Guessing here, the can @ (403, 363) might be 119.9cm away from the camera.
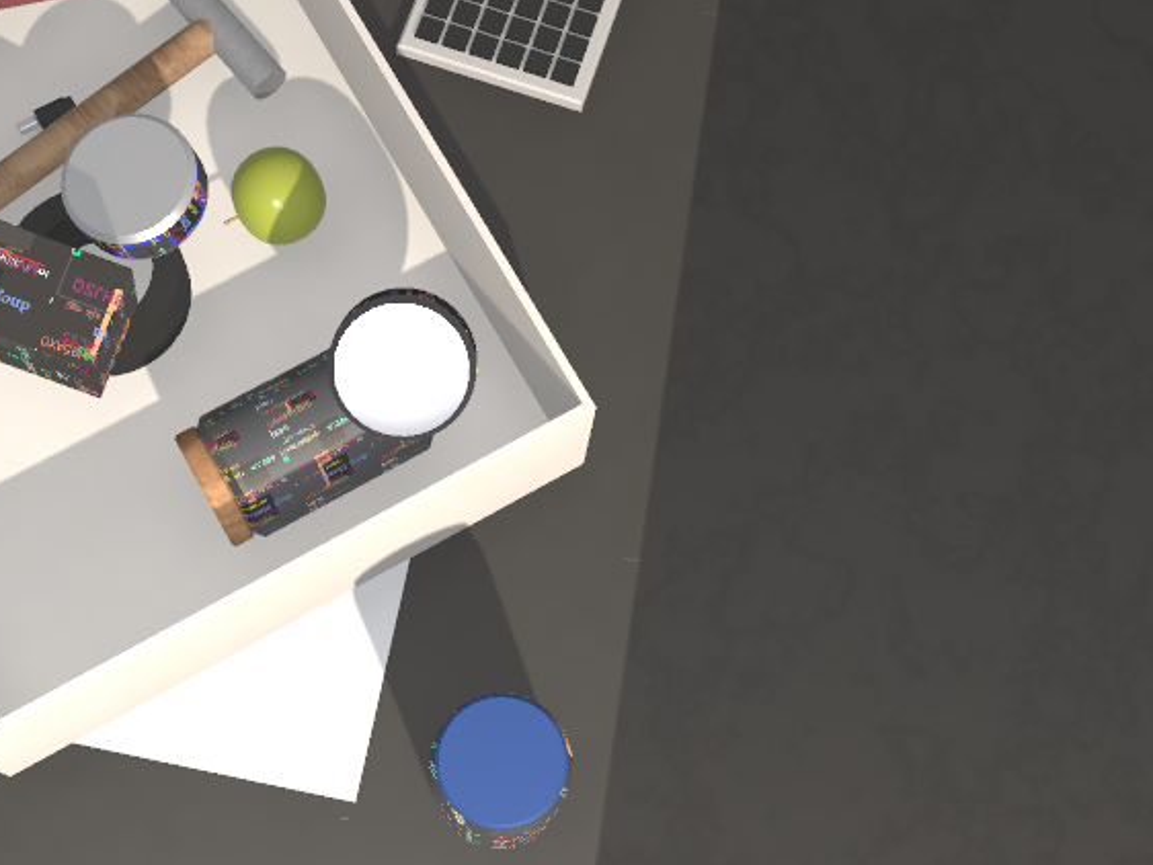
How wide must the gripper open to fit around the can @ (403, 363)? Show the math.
Distance ≈ 104.4 cm
Endpoints: (329, 363), (476, 363)
Apparent size = 476 - 329 = 147 px
Focal length ≈ 1840 px
Physical size = distance · apparent size / focal length = 104.4 · 147 / 1840 = 8.3 cm
